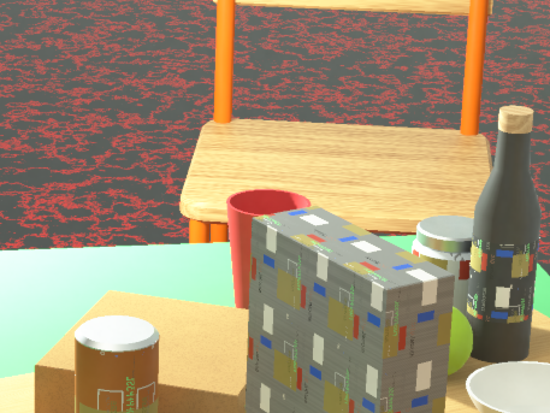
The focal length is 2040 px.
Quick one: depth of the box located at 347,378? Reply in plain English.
I'd estimate 1.49 metres.
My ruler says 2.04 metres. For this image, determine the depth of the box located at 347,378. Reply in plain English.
2.04 metres.
